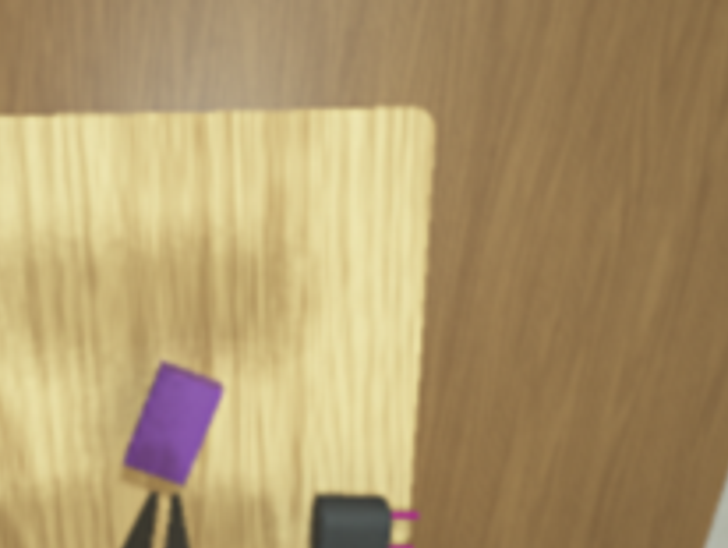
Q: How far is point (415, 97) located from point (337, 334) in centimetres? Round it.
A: 11 cm
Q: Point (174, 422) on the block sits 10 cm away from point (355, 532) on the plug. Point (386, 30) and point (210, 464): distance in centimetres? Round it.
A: 21 cm
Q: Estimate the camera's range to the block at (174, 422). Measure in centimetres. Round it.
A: 26 cm
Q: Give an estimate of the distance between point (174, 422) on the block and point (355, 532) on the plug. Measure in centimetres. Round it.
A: 10 cm
